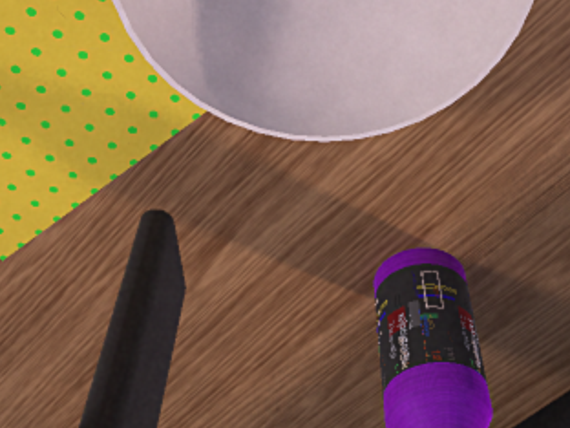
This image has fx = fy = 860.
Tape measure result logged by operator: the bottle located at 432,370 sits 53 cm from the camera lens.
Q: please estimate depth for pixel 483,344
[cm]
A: 67.7 cm
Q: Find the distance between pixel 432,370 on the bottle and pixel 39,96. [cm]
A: 29 cm
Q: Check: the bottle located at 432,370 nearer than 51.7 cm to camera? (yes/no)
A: No
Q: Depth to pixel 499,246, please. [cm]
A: 60.5 cm
